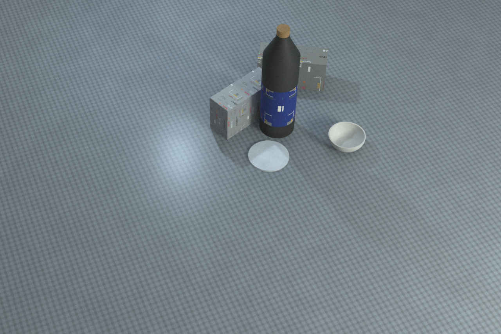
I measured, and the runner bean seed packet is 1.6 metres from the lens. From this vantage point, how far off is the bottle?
1.97 metres
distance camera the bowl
2.11 metres
